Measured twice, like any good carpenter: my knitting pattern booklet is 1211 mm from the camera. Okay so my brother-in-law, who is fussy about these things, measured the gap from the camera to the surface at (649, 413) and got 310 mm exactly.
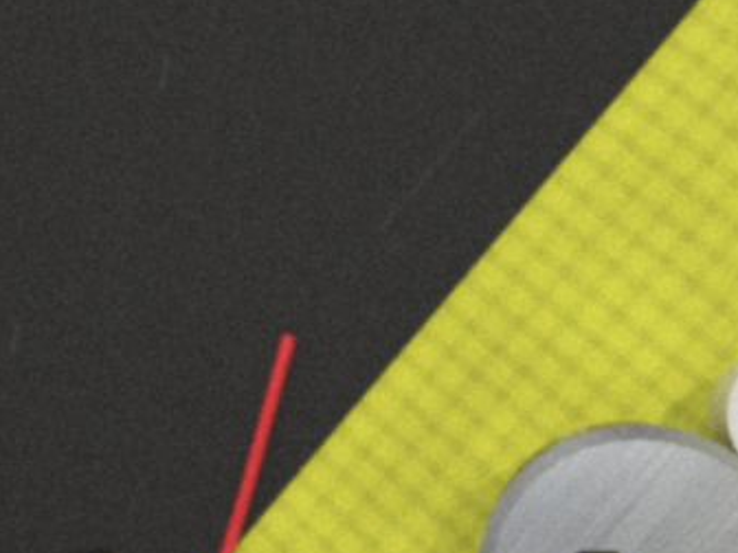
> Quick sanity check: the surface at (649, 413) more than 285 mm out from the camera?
Yes
